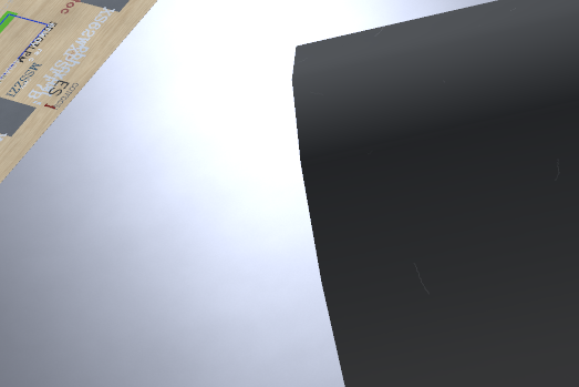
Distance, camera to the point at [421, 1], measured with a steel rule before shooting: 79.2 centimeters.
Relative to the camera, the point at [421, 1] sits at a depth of 79.2 centimeters.
